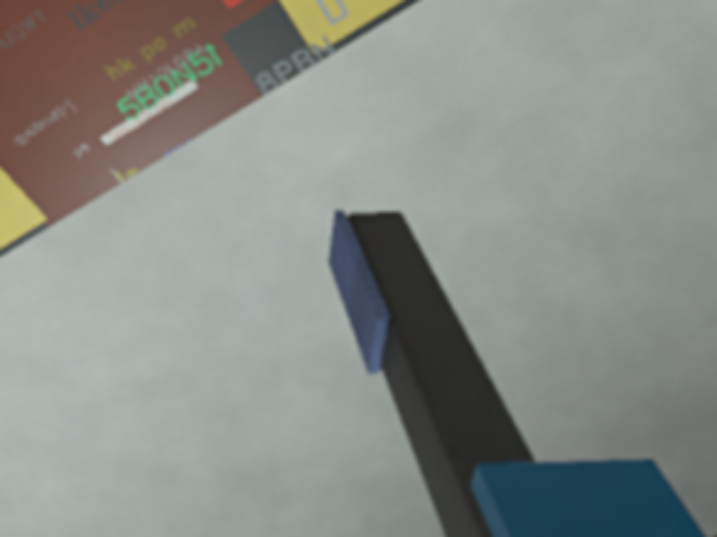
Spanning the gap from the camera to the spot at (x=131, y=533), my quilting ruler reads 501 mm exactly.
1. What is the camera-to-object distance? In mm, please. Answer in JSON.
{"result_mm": 501}
